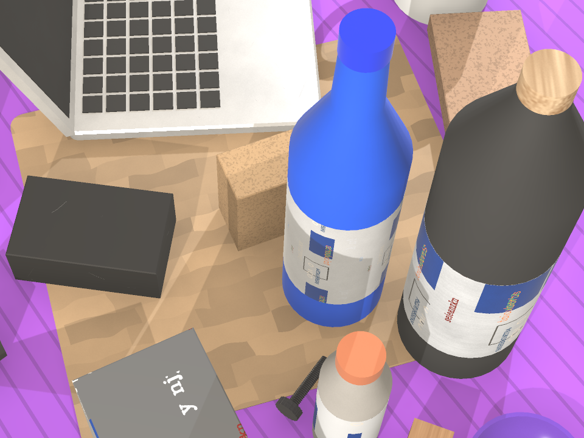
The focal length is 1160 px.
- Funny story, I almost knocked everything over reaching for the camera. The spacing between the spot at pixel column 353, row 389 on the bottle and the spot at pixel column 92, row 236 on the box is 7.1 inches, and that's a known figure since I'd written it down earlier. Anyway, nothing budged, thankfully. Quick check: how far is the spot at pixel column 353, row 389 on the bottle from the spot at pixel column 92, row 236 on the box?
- 7.1 inches.
